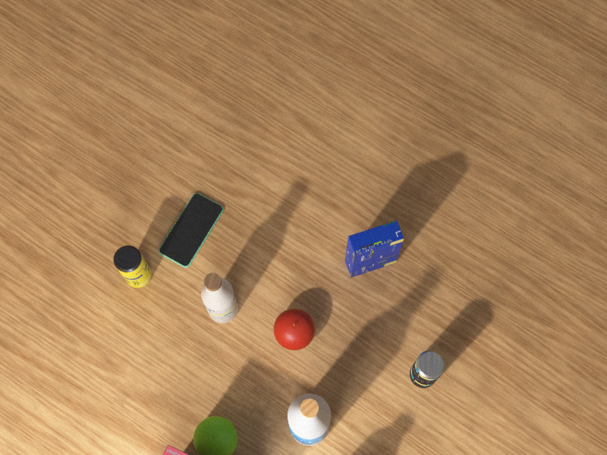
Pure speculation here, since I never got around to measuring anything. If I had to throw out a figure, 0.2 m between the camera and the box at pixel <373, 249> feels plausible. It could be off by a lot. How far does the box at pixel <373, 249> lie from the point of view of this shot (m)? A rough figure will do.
1.8 m
